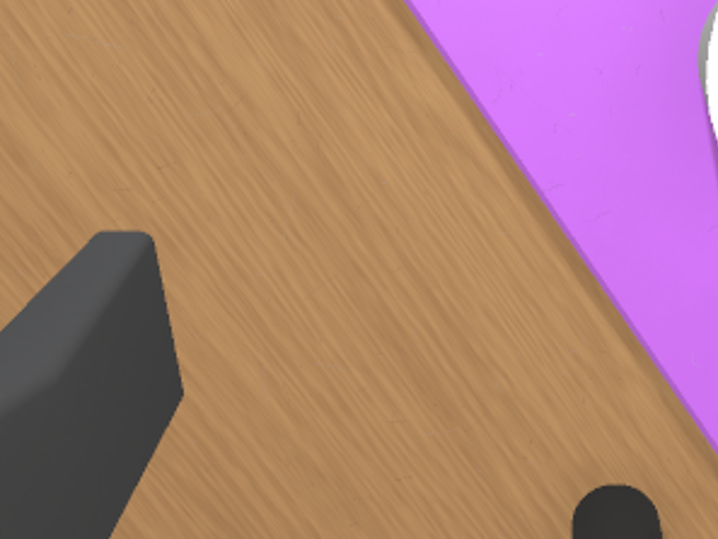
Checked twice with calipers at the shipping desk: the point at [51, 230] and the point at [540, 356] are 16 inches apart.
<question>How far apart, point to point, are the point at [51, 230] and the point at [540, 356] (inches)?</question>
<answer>16 inches</answer>
